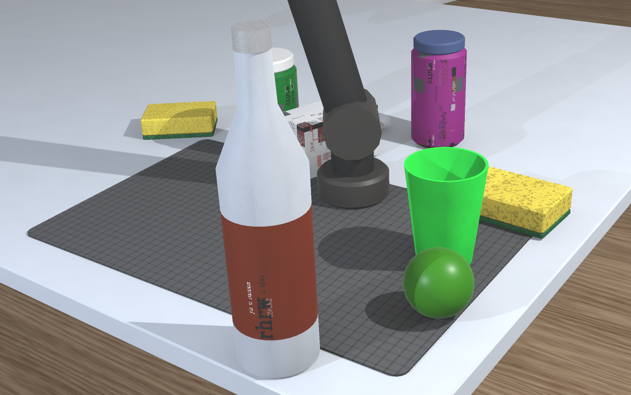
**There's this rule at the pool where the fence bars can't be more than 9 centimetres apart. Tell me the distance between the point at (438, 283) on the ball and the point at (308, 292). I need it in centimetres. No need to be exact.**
about 13 centimetres

